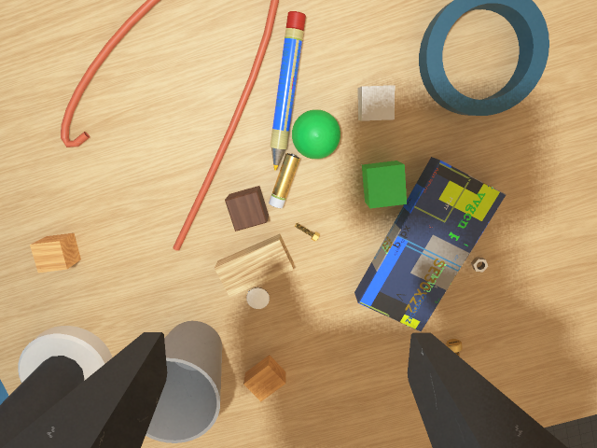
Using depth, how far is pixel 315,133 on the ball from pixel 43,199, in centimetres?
~26.8 centimeters
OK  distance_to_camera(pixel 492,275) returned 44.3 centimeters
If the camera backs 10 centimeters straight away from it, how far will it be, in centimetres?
54.3 centimeters
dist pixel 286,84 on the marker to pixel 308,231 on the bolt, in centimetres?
~13.7 centimeters
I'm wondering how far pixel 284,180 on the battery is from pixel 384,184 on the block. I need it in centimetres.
~9.1 centimeters
